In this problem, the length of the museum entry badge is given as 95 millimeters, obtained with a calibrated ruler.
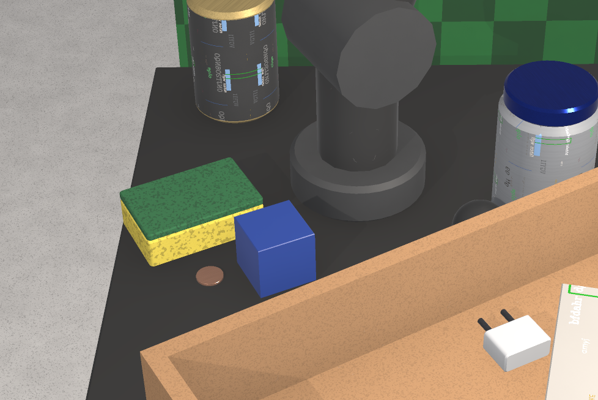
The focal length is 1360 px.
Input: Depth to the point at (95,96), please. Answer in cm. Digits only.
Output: 280.1
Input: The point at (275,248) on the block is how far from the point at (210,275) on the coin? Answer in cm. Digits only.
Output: 6.8
